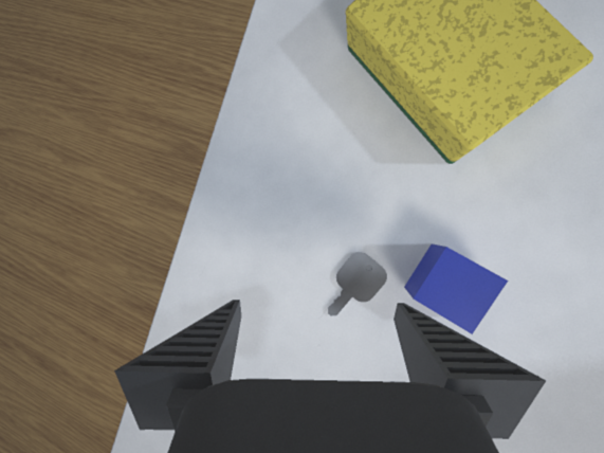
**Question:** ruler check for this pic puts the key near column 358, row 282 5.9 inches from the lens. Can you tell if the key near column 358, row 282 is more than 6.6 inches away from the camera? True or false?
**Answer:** False.

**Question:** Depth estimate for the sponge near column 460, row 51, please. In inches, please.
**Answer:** 4.6

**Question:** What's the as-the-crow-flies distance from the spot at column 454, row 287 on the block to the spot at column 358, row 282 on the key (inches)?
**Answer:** 1.8

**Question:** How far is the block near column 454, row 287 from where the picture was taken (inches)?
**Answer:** 4.7

